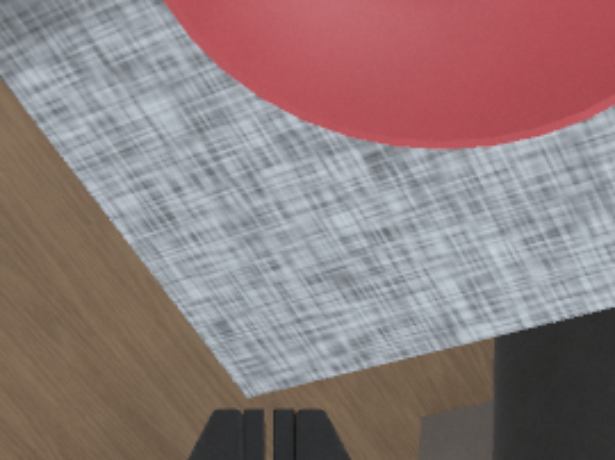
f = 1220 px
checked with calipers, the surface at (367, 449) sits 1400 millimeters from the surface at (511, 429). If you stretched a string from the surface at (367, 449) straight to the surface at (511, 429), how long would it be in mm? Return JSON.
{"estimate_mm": 1400}

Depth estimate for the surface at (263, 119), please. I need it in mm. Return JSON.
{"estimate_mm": 383}

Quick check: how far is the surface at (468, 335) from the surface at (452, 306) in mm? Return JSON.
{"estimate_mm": 15}

